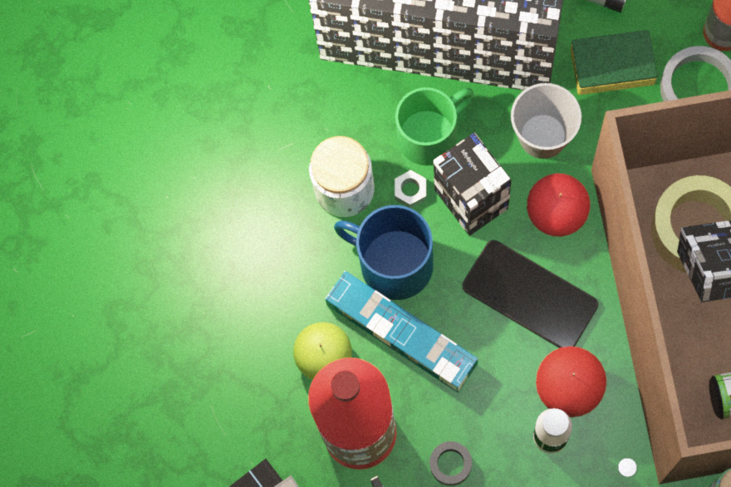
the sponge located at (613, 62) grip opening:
0.07 metres
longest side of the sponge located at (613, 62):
0.1 metres
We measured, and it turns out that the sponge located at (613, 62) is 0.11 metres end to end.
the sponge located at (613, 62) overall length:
0.11 metres
